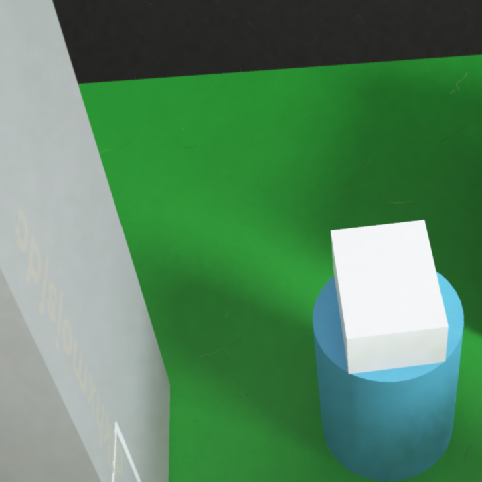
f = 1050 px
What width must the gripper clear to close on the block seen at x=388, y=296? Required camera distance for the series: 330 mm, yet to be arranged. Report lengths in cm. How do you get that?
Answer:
Distance from the camera ≈ 20.3 cm
Edges: (339, 303), (439, 288)
Size in pixels = sqrt((439 - 339)^2 + (303 - 288)^2) = 101 px
Physical size = distance from the camera * size in pixels / focal length = 20.3 * 101 / 1050 = 2.0 cm
